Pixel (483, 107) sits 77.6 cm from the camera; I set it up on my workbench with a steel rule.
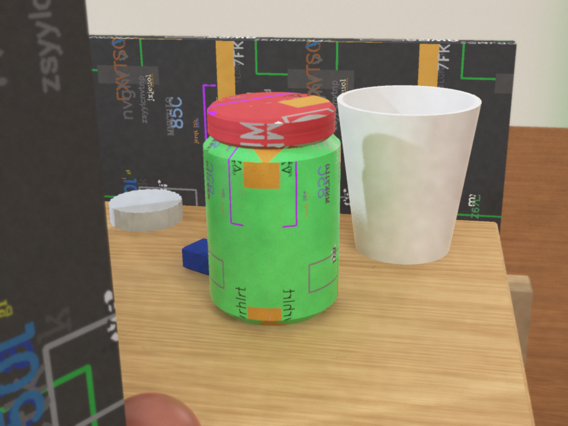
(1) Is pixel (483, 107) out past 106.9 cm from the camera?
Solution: no
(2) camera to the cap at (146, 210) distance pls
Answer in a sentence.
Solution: The camera is 69.3 cm from the cap at (146, 210).
